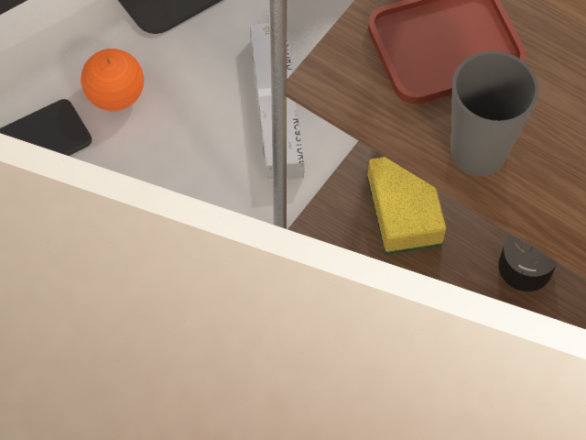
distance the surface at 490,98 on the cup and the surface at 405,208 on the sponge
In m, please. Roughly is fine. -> 0.32 m
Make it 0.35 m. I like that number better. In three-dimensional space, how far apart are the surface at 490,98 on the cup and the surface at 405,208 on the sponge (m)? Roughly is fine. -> 0.32 m
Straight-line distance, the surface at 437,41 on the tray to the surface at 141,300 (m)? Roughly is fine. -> 0.37 m
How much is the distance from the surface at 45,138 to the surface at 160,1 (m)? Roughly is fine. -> 0.23 m
